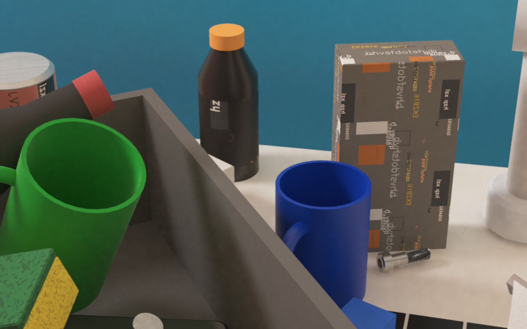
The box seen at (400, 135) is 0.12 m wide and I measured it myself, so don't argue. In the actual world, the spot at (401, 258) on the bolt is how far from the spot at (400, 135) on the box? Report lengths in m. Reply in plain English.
Between the spot at (401, 258) on the bolt and the spot at (400, 135) on the box, the distance is 0.13 m.
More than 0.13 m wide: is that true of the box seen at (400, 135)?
no
